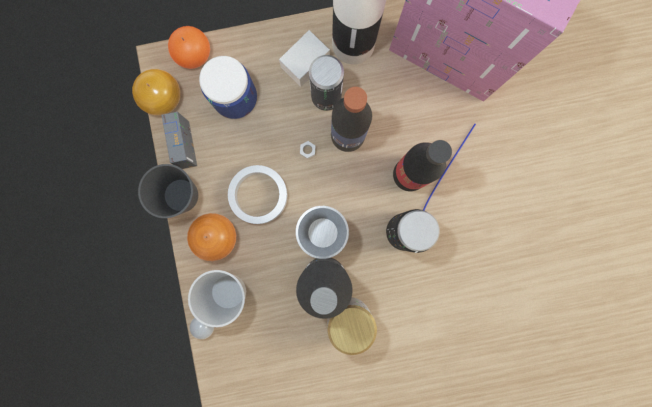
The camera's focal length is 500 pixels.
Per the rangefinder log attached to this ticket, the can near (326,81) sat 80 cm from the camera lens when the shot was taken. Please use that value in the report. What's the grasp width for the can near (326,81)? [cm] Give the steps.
Distance from the camera ≈ 80.0 cm, as given
Edge pixels: (309, 82), (342, 82)
Size in the image = 342 − 309 = 33 px
Physical size = distance from the camera × size in the image ÷ focal length = 80.0 × 33 ÷ 500 = 5.3 cm
